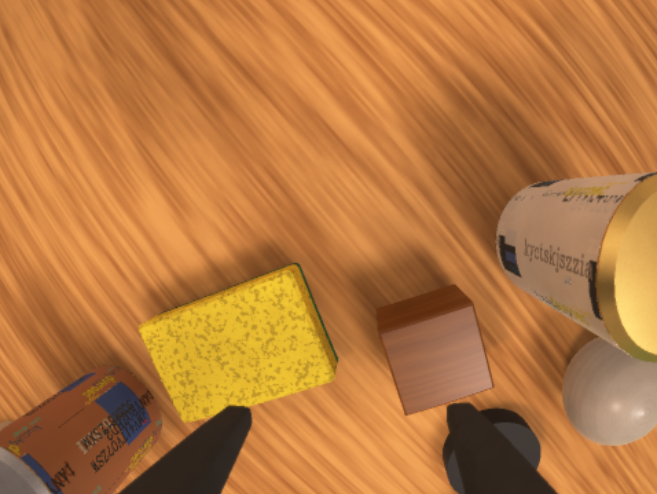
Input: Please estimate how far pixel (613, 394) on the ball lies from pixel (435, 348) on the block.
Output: 9.8 centimetres
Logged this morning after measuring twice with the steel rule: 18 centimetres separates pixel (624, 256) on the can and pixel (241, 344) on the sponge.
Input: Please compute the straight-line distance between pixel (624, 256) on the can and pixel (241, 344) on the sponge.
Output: 18 centimetres
